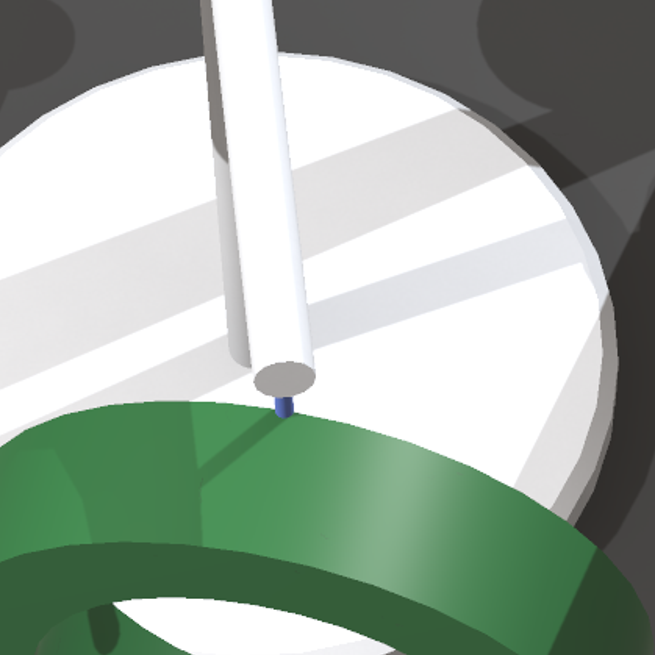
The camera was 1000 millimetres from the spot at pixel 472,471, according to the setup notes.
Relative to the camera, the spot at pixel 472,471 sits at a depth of 1000 millimetres.
